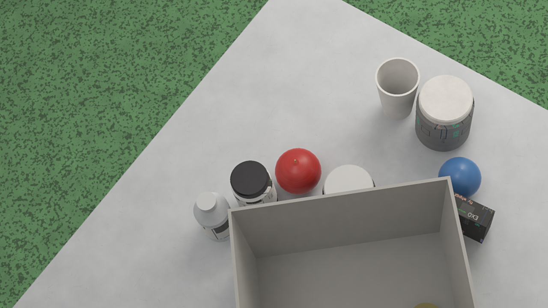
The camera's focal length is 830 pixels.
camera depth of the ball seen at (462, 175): 4.1 ft
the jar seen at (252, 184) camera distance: 4.1 ft
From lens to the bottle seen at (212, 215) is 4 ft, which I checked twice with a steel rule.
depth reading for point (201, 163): 4.5 ft
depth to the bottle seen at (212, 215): 4 ft
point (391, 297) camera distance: 4 ft
